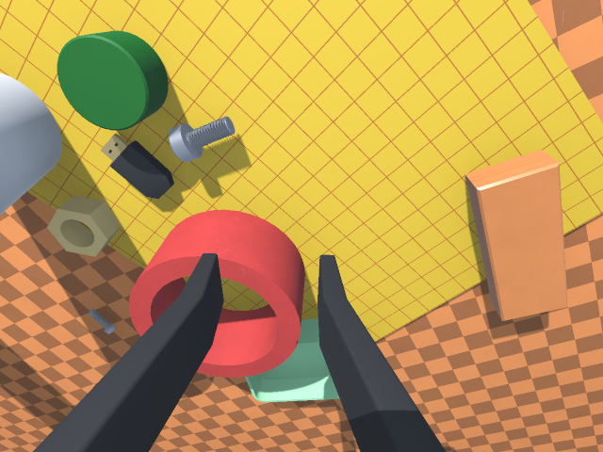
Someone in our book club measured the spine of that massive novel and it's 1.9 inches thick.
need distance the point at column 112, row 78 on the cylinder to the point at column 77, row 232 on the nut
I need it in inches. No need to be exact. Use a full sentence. Taking depth into account, the point at column 112, row 78 on the cylinder and the point at column 77, row 232 on the nut are 5 inches apart.
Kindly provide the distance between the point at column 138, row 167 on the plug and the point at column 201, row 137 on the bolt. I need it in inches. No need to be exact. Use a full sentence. Taking depth into account, the point at column 138, row 167 on the plug and the point at column 201, row 137 on the bolt are 2 inches apart.
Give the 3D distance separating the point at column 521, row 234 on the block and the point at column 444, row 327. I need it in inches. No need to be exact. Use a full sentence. The 3D distance between the point at column 521, row 234 on the block and the point at column 444, row 327 comes to 4 inches.
